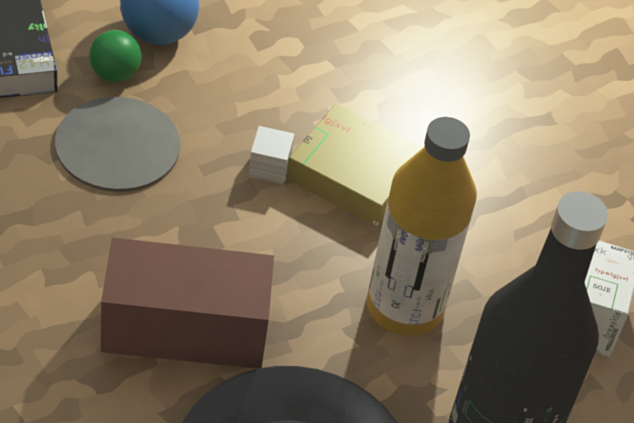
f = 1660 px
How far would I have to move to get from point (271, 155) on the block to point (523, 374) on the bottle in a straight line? about 37.5 centimeters
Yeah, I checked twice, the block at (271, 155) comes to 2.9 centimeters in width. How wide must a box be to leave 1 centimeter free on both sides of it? 4.9 centimeters
